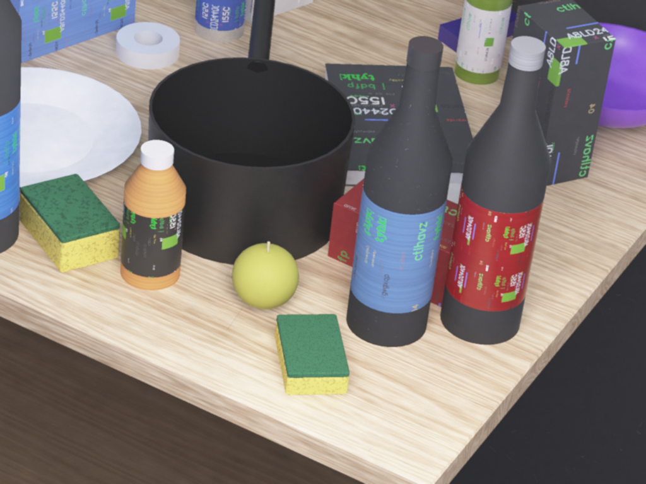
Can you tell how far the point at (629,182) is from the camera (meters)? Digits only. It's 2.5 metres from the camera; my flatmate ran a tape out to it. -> 2.5
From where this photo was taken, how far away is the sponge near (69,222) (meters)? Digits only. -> 2.25
